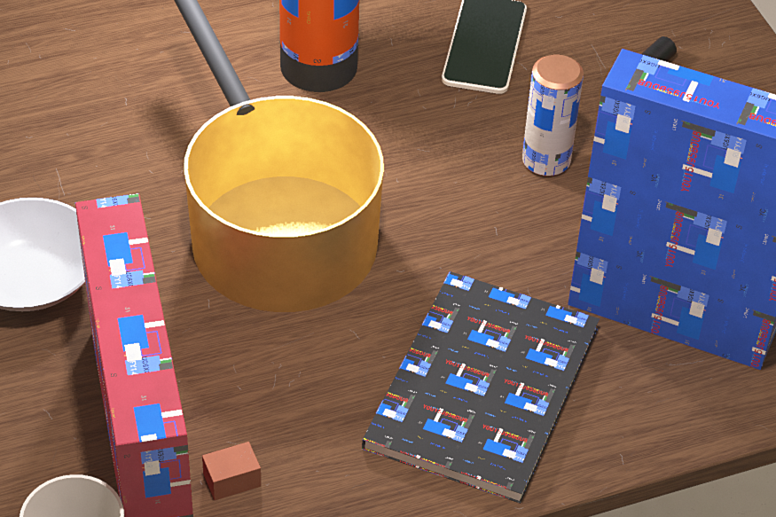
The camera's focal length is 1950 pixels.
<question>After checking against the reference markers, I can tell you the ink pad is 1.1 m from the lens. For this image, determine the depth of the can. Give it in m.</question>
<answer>2.04</answer>
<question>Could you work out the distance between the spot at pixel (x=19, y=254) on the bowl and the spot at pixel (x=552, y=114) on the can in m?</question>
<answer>0.57</answer>
